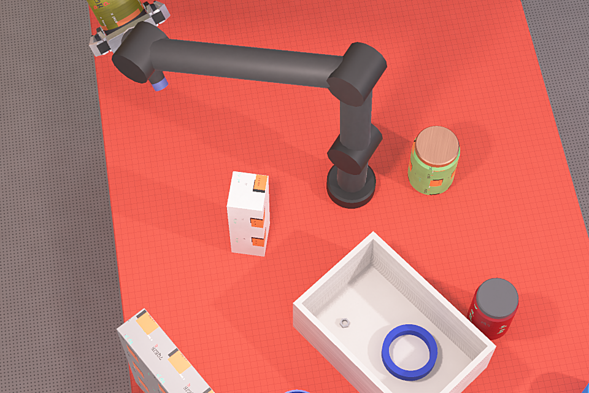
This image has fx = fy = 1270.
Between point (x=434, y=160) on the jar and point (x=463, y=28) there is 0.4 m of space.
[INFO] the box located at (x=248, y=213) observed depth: 2.2 m
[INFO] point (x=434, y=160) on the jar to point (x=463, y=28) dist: 0.4 m
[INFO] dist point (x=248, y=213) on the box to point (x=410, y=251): 0.35 m
